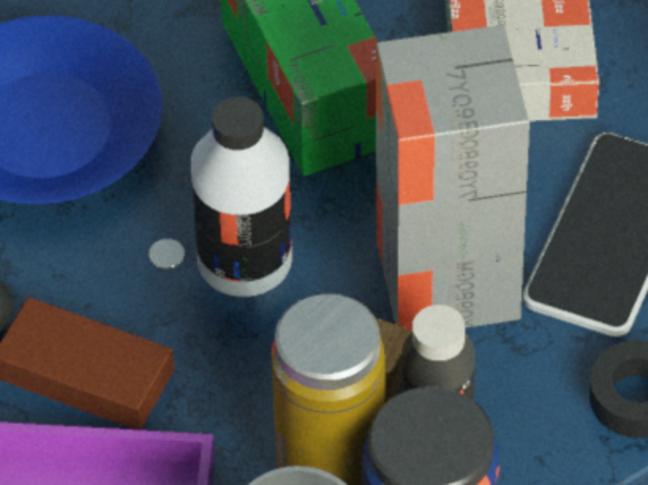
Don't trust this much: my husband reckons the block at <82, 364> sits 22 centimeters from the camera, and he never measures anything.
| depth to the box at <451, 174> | 227 centimeters |
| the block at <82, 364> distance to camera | 236 centimeters |
